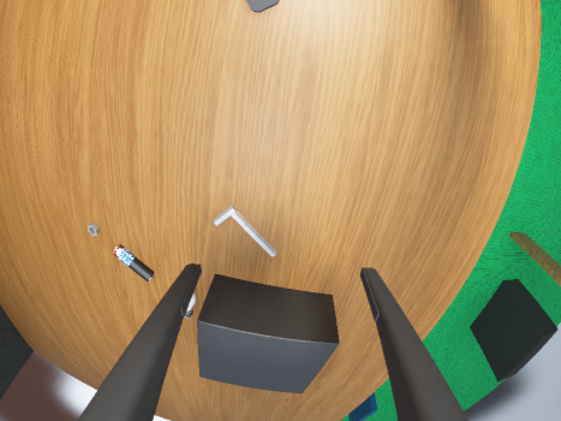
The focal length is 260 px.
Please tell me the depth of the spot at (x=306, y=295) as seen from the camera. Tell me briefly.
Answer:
Looks like 24.9cm.
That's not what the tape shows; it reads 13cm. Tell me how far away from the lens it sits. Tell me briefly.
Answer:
You said it's 13cm.
